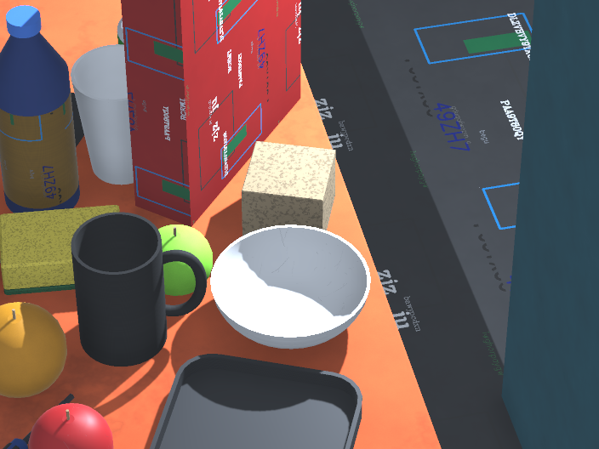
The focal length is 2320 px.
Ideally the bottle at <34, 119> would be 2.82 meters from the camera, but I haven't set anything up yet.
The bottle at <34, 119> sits 2.05 meters from the camera.
